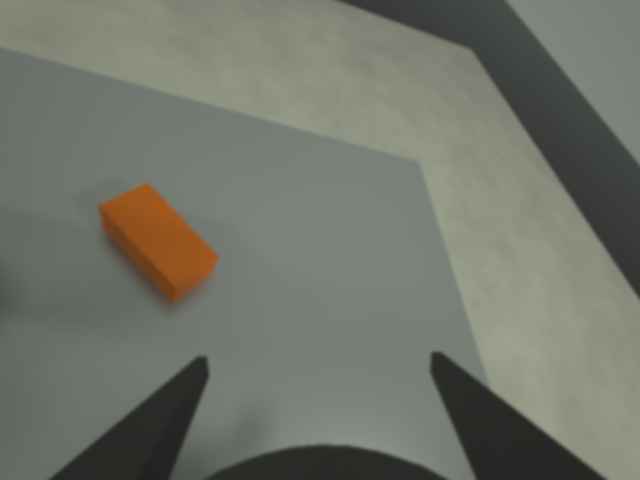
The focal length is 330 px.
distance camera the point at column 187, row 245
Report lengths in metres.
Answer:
0.209 m
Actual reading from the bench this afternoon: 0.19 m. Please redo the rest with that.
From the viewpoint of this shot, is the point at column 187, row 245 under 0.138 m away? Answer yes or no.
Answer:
No
